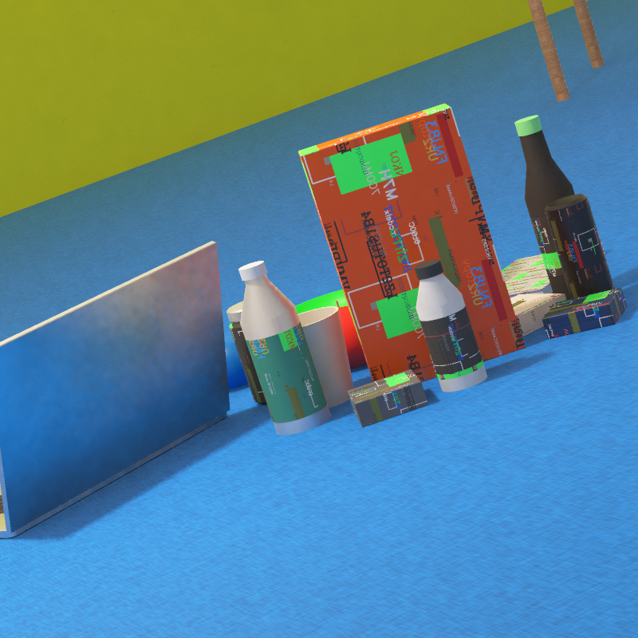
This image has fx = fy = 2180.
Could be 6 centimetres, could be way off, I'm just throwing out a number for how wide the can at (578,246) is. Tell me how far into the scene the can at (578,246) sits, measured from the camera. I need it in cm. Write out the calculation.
Actual span ≈ 5.2 cm
Edges: (558, 252), (600, 239)
Apparent span = sqrt((600 - 558)^2 + (252 - 239)^2) = 44 px
Depth = focal length * actual span / apparent span = 2180 * 5.2 / 44 = 257.6 cm
